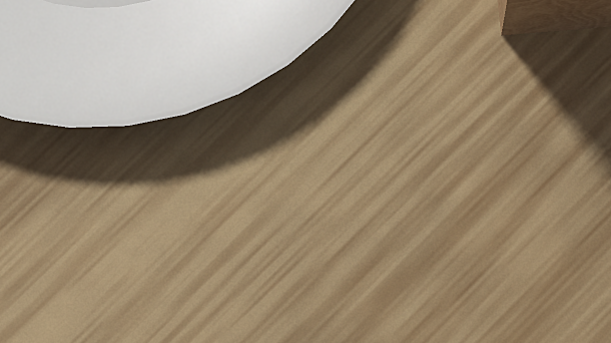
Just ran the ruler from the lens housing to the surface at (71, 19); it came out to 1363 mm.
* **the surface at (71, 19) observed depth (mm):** 1363
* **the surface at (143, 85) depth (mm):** 1338
